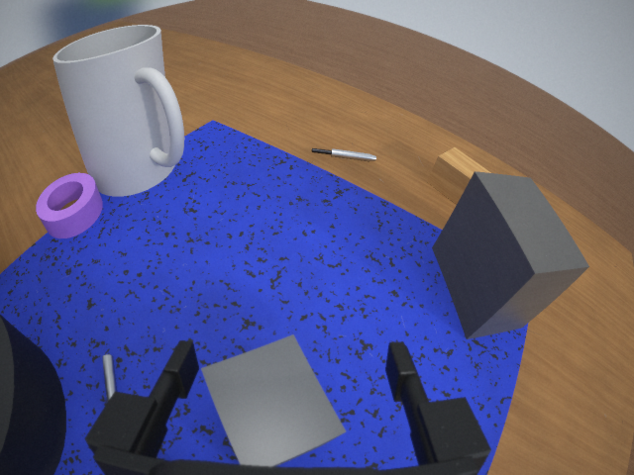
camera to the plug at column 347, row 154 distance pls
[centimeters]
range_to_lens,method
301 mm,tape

30.1 cm

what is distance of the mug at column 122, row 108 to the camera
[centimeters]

18.5 cm

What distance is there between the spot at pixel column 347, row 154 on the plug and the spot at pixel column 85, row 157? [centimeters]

22.6 cm

